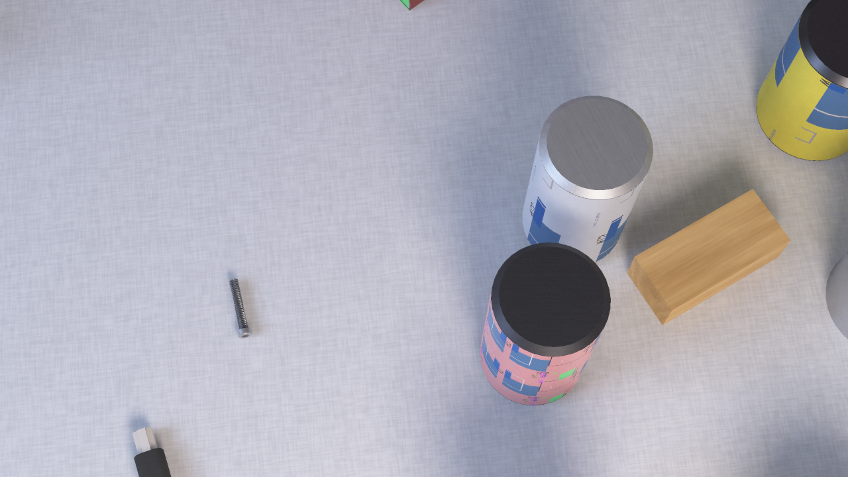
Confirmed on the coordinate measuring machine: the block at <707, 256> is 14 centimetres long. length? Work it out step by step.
True span = 14.0 cm (from the question)
So the length is 14.0 cm.
